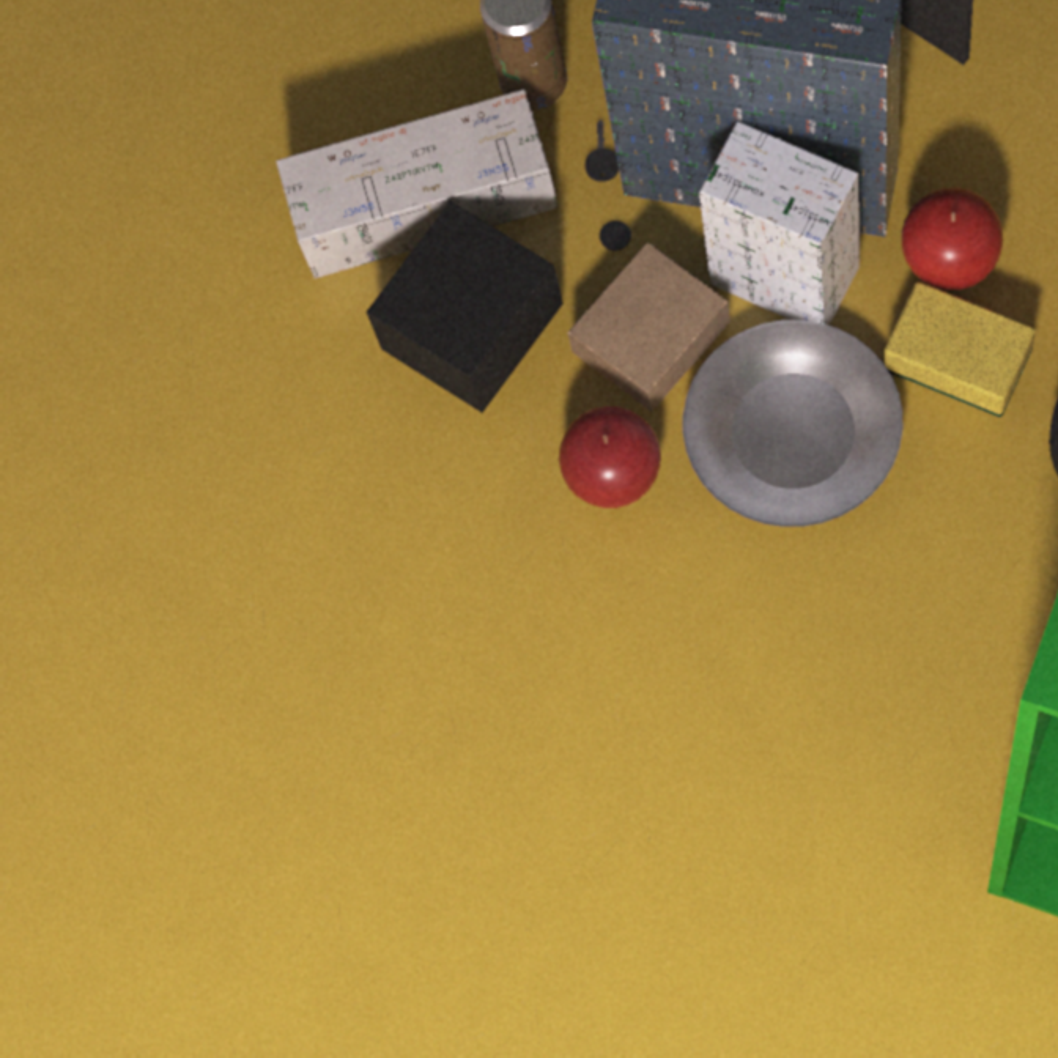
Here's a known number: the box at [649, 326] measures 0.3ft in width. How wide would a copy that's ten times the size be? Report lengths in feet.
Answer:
3ft
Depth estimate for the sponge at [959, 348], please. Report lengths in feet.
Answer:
6.8ft
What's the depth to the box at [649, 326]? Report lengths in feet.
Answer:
6.8ft
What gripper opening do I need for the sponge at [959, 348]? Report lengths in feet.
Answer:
0.2ft
